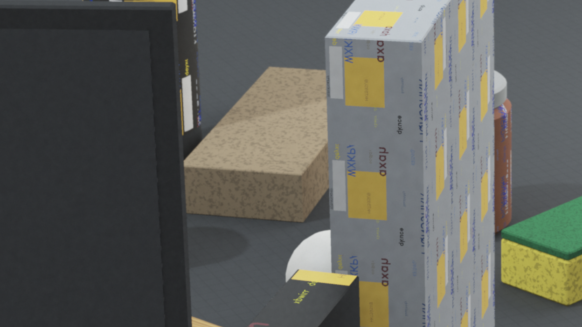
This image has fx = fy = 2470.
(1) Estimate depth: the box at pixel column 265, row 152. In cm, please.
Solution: Its depth is about 189.9 centimetres.
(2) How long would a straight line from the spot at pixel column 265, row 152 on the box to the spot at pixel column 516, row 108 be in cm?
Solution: Estimated: 28.6 centimetres.
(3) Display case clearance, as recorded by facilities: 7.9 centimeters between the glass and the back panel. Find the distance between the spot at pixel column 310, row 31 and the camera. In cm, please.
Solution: Roughly 230.6 centimetres.
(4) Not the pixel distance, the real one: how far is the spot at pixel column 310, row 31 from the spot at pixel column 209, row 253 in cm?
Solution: Roughly 53 centimetres in a straight line.
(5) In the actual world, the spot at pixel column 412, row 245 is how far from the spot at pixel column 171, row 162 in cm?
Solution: Just about 44.8 centimetres.
